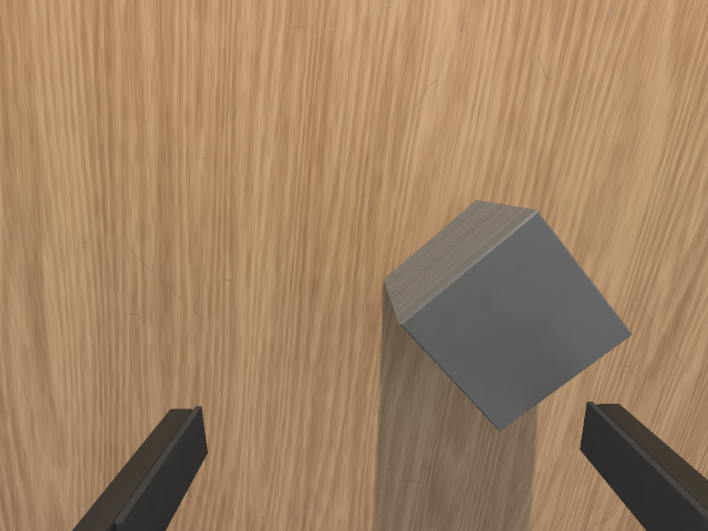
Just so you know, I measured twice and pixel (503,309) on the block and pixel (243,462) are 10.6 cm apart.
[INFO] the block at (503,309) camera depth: 7.7 cm
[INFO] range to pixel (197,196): 10.7 cm
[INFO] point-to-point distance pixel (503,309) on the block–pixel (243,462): 10.6 cm
